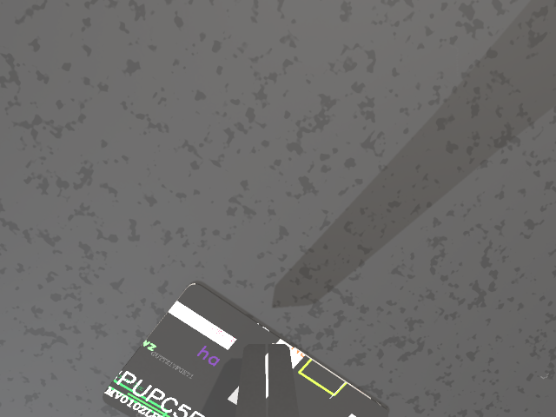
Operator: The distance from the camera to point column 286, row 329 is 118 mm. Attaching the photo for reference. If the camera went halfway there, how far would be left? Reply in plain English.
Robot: That comes to 59 mm.
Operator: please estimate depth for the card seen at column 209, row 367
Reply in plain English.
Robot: The camera is separated from the card seen at column 209, row 367 by 118 mm.
